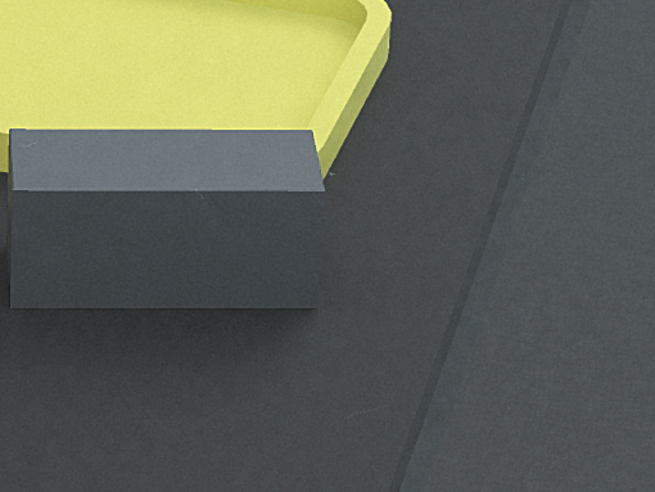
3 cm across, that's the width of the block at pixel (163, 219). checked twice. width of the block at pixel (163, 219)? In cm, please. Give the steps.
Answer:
Real size = 3.0 cm (as stated)
So the width is 3.0 cm.
